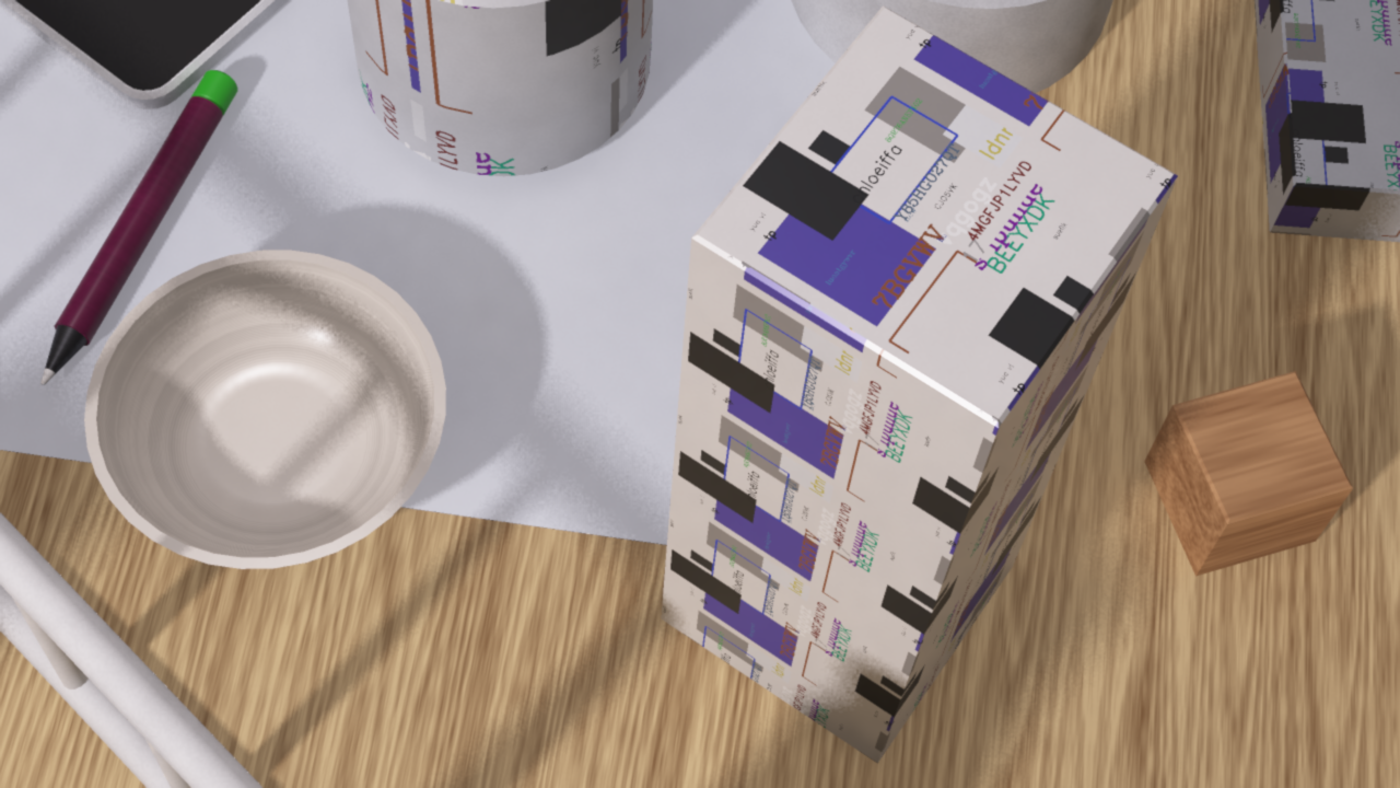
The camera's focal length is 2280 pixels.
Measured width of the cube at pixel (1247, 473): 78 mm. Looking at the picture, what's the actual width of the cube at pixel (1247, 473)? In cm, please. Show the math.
Physical span ≈ 7.8 cm (from the question)
So the width is 7.8 cm.
